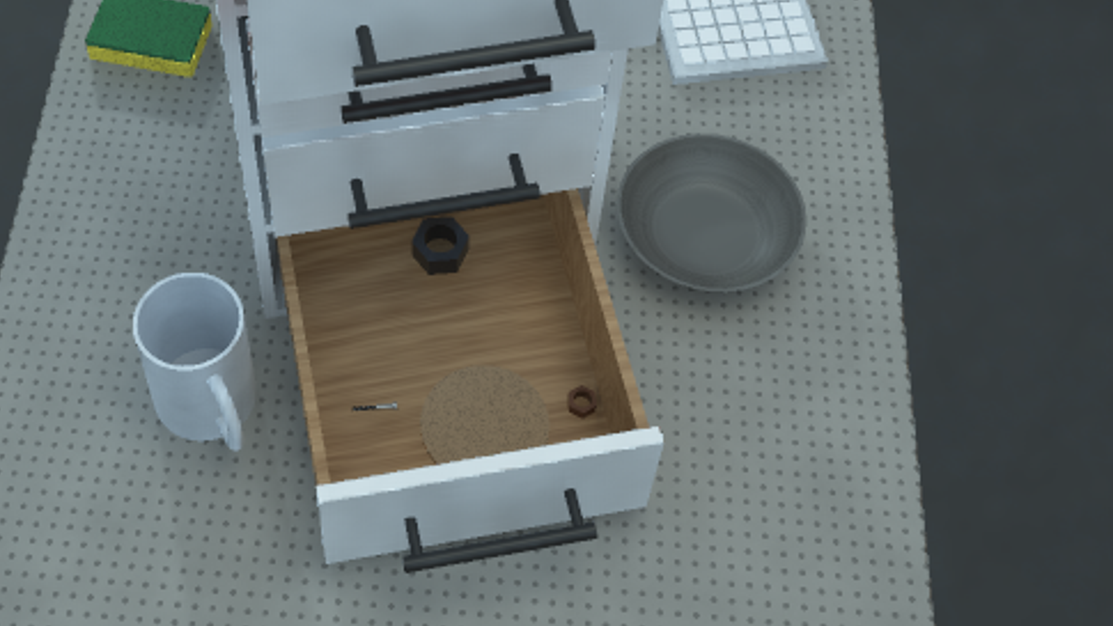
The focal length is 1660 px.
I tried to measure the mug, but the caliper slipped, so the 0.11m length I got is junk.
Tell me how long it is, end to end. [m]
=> roughly 0.13m
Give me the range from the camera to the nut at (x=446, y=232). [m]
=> roughly 1.28m
